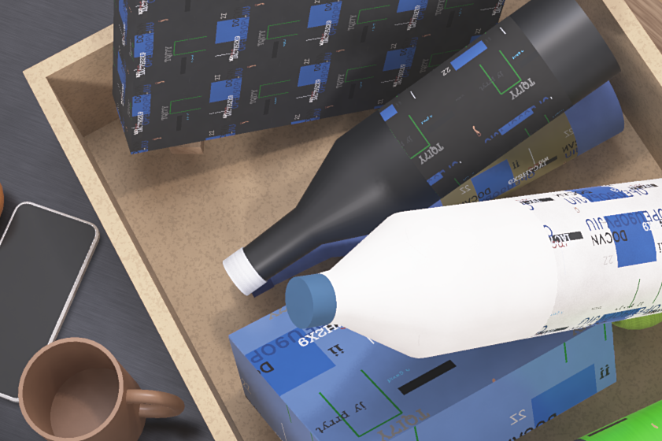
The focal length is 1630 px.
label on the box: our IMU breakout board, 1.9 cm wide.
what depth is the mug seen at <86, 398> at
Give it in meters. About 1.221 m
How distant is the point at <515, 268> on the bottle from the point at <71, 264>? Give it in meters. About 0.424 m
